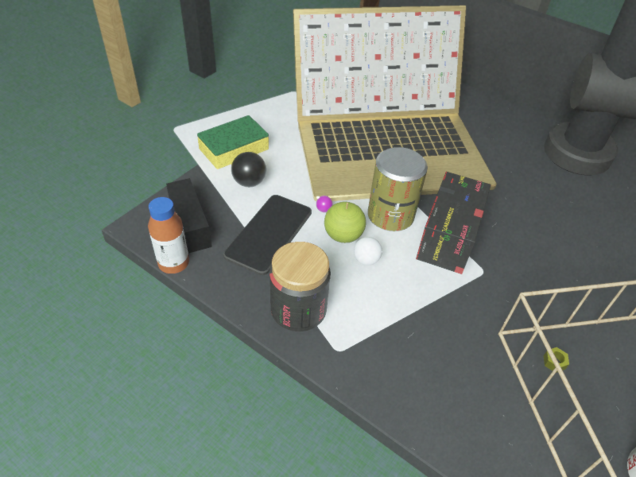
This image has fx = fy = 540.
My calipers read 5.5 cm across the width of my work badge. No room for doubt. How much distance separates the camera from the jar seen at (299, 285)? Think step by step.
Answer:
Actual size ≈ 7.0 cm
Opposite edges: (270, 286), (328, 286)
Size in the image = 328 - 270 = 58 px
Distance from the camera = focal length × actual size / size in the image = 540 × 7.0 / 58 = 65.2 cm
